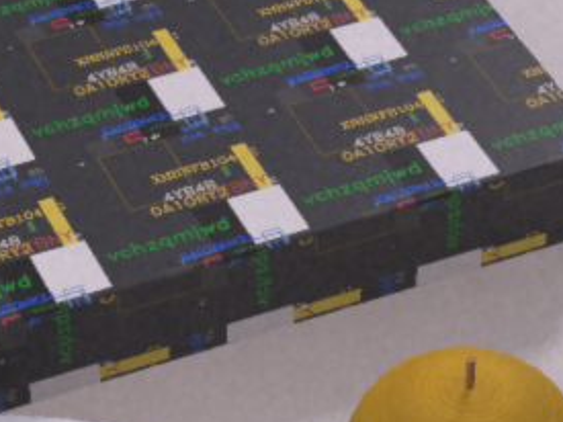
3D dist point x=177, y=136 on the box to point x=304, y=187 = 4.7 cm
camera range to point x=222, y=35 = 99.1 cm
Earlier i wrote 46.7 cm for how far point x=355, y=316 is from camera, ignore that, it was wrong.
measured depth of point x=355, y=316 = 94.2 cm
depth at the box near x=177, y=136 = 95.2 cm
